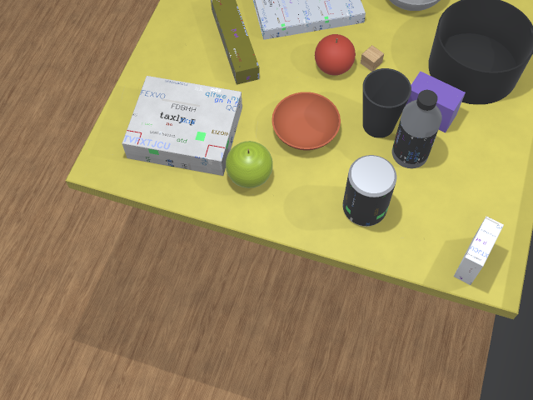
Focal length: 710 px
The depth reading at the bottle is 112.2 centimetres.
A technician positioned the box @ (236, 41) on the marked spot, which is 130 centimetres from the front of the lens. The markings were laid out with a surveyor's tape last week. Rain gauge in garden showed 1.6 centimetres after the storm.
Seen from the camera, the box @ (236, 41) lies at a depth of 130 centimetres.
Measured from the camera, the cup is 122.7 centimetres away.
